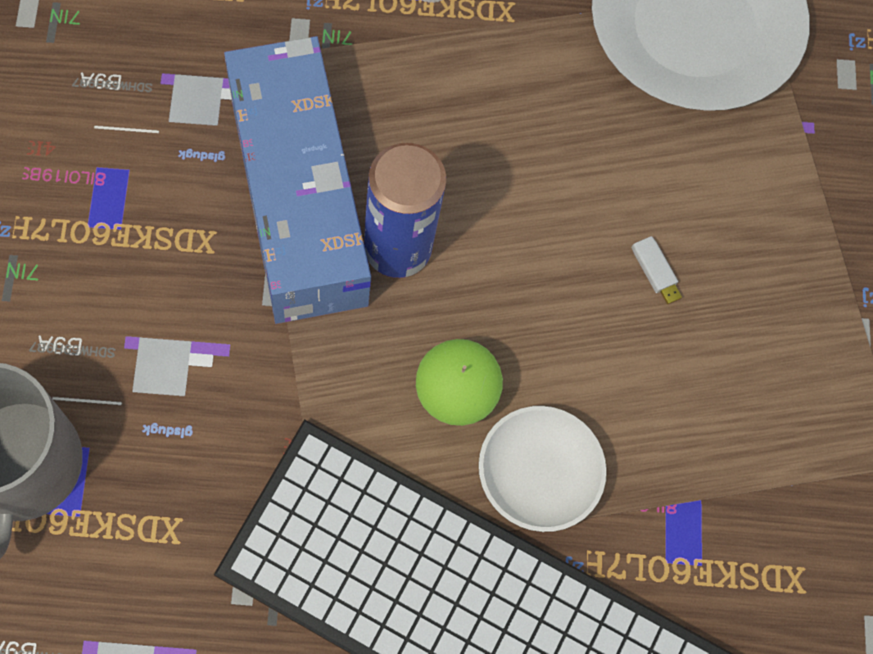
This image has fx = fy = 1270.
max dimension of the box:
21 cm.
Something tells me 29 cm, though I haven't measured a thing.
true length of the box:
21 cm.
